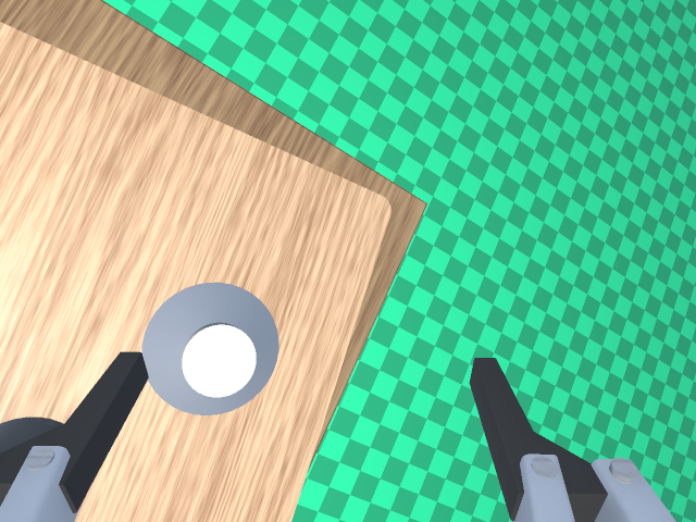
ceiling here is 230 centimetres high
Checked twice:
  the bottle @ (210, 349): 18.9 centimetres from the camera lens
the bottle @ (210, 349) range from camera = 18.9 centimetres
